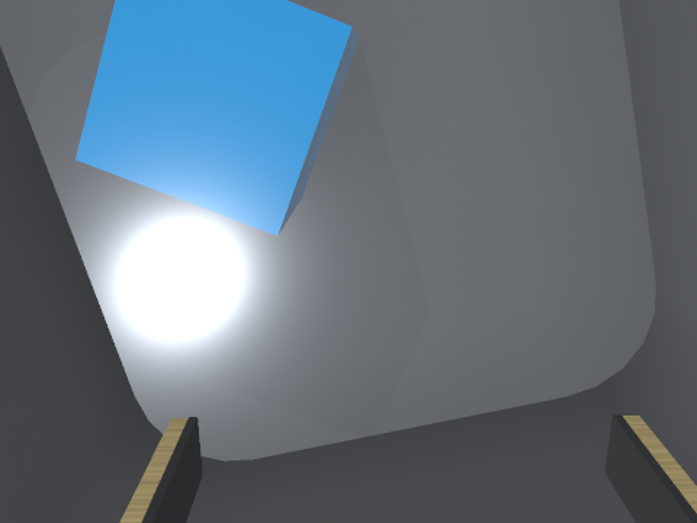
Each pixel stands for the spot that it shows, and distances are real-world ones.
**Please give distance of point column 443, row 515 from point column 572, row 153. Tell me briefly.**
Approximately 11.1 cm.

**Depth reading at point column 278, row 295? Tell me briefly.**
Estimated at 20.9 cm.

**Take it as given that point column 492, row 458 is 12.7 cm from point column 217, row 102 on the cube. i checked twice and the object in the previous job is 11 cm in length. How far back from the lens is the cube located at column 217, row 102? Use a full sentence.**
The camera is 14 cm from the cube located at column 217, row 102.

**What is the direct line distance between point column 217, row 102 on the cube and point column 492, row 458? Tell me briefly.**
It comes to 12.7 cm.

